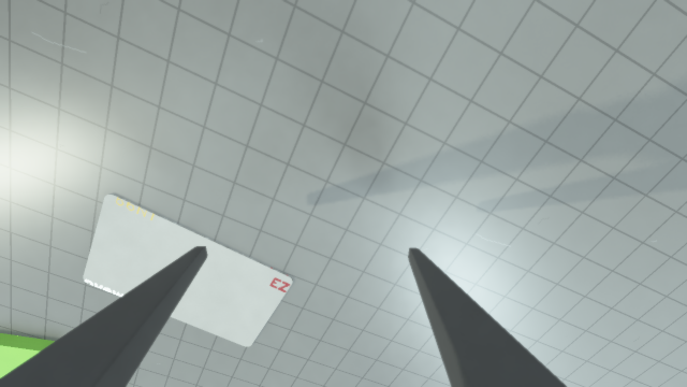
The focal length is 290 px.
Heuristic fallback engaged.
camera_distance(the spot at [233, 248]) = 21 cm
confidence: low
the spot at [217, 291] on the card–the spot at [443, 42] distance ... 14 cm
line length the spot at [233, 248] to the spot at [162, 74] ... 7 cm
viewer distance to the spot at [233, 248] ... 13 cm
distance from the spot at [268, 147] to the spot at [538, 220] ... 11 cm
